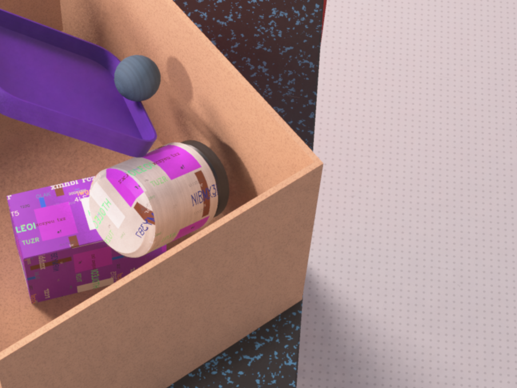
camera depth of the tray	115 cm
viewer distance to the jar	111 cm
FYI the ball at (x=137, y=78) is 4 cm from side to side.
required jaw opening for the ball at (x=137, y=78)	4 cm
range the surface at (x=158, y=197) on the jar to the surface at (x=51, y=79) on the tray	15 cm
